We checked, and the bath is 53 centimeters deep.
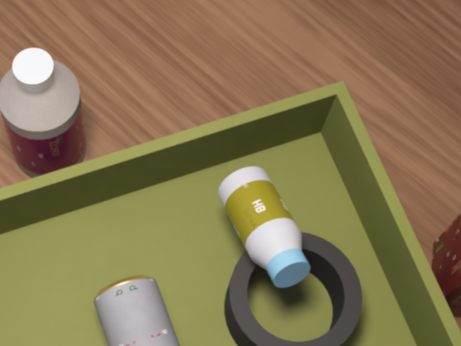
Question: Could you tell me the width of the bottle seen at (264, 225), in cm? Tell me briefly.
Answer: It's about 4.1 centimeters across.

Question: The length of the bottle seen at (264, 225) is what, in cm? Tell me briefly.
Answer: I'd put the bottle seen at (264, 225) at 10 centimeters.

